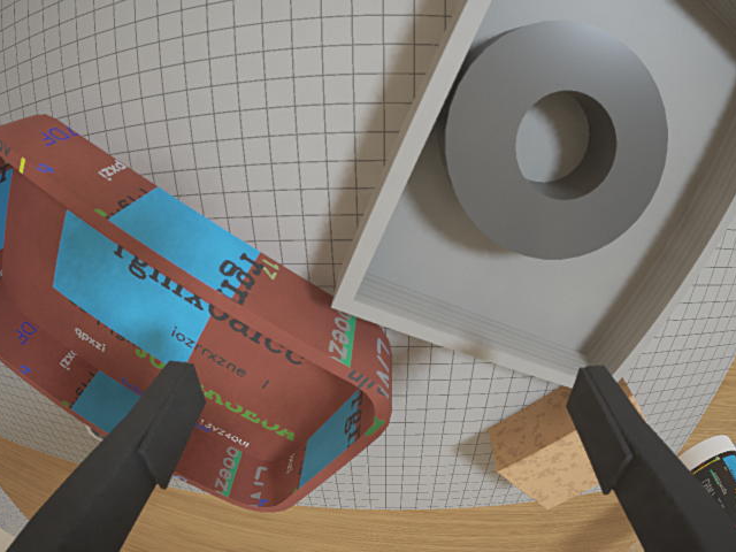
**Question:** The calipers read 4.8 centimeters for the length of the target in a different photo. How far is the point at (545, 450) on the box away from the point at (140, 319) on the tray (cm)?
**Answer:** 18.4 centimeters

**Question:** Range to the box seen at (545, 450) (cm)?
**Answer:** 15.3 centimeters

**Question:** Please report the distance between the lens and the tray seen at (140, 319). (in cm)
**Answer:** 16.1 centimeters

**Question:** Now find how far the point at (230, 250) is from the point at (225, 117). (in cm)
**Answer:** 4.5 centimeters

